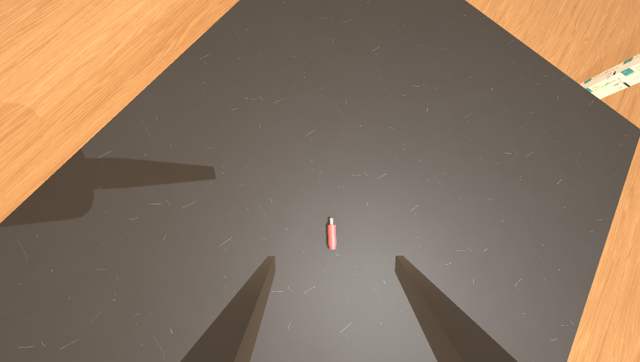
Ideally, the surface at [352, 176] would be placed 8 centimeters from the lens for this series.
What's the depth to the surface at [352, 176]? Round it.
44 centimeters

